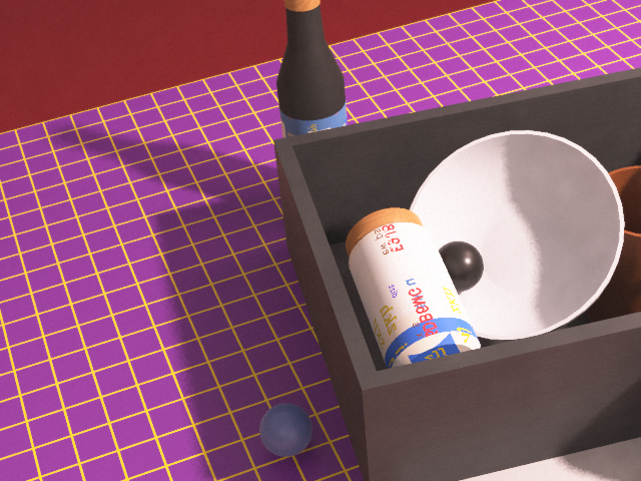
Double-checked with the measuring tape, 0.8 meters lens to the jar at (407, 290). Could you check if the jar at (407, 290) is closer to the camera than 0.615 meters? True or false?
False

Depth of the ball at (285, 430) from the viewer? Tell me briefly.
The camera is 0.848 meters from the ball at (285, 430).

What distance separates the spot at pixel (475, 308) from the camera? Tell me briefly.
It's 0.9 meters away.

